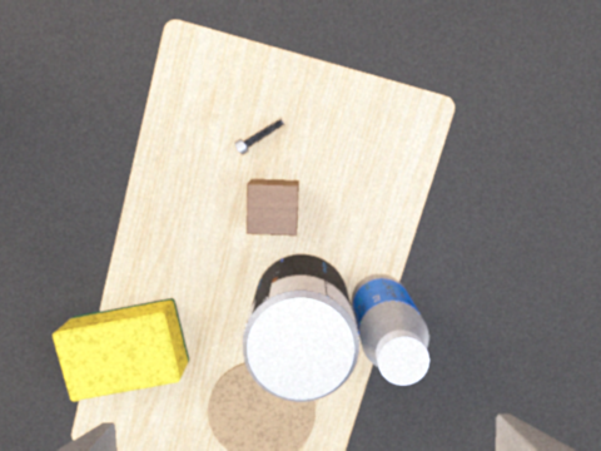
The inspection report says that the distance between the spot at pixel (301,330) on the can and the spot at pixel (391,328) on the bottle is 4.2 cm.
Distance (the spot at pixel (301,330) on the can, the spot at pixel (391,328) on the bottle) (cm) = 4.2
